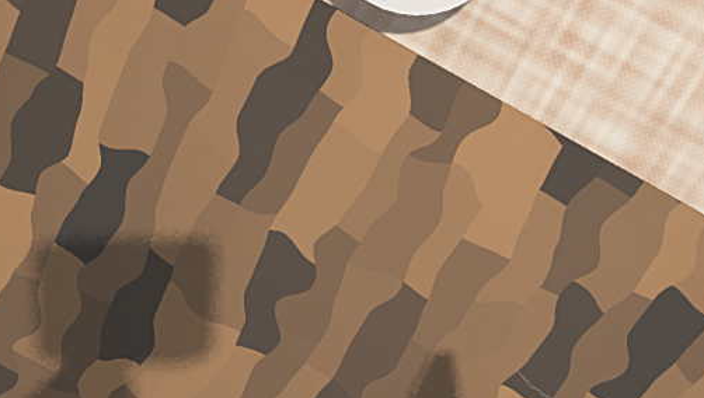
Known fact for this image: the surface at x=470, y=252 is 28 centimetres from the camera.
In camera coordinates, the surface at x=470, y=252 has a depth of 28 centimetres.
